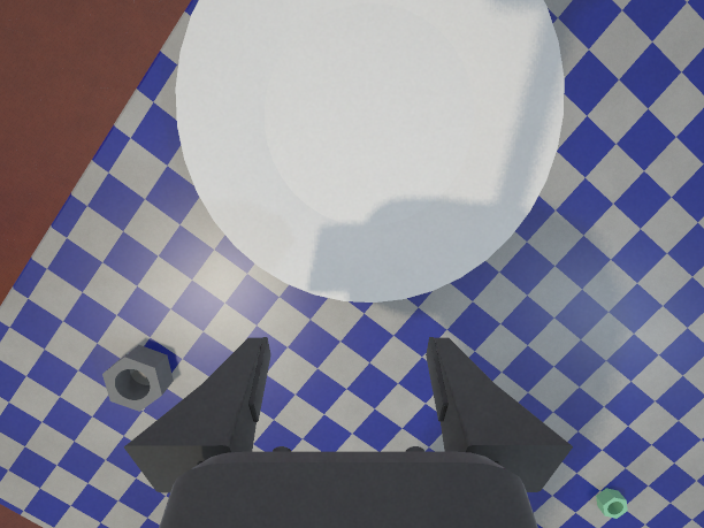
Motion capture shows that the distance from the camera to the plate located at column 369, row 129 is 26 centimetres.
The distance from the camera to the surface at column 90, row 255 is 28.1 centimetres.
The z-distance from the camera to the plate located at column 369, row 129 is 26 centimetres.
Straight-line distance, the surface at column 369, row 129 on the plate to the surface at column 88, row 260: 22.1 centimetres.
